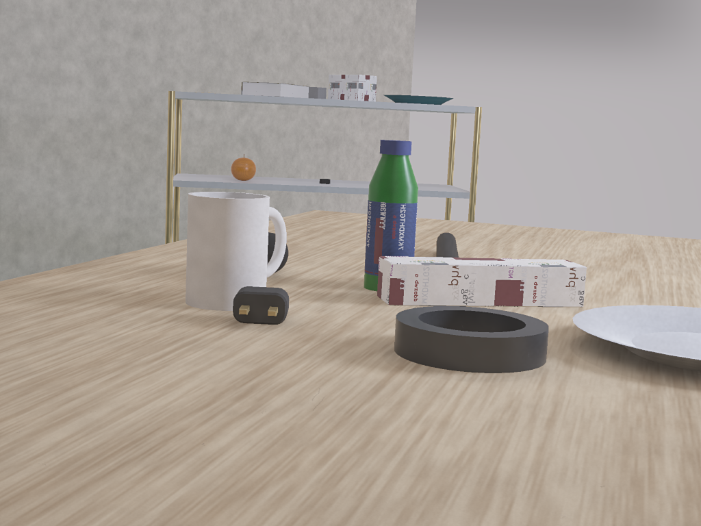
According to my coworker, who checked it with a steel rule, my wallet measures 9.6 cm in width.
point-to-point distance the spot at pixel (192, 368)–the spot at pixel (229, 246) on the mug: 19.6 cm
